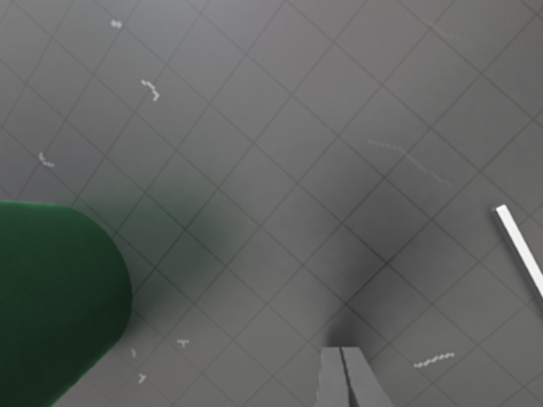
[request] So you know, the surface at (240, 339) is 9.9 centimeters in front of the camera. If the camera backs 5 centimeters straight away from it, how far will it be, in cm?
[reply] 14.9 centimeters
